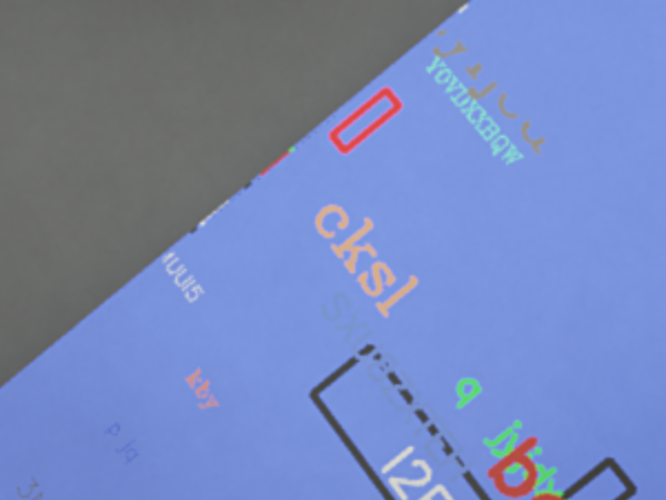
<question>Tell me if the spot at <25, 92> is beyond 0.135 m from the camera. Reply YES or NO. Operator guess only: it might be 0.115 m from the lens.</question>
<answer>YES.</answer>
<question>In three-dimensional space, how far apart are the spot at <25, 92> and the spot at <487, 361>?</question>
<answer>0.101 m.</answer>
